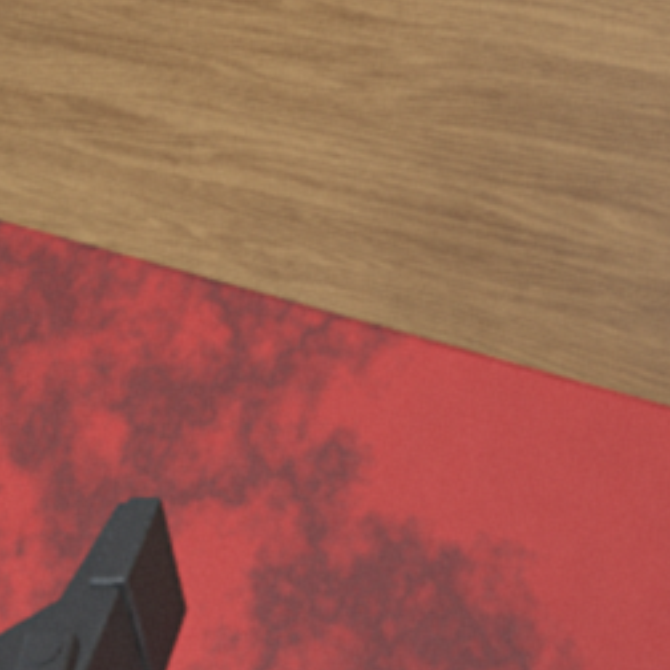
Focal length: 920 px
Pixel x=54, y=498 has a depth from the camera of 0.412 m.
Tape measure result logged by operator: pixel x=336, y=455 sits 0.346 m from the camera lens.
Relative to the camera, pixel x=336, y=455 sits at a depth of 0.346 m.
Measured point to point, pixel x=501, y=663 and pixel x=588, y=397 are 0.09 m apart.
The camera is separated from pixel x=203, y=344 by 0.379 m.
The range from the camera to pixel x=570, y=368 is 0.955 m.
